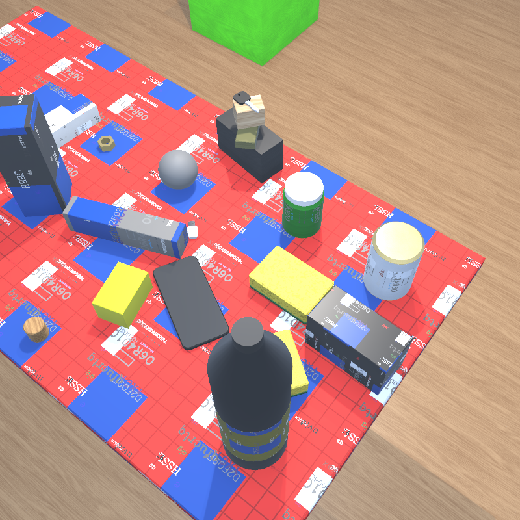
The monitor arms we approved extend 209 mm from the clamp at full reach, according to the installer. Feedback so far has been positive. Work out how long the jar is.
Roughly 106 mm.
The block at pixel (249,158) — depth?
1049 mm from the camera.
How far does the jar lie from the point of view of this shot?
It's about 931 mm away.
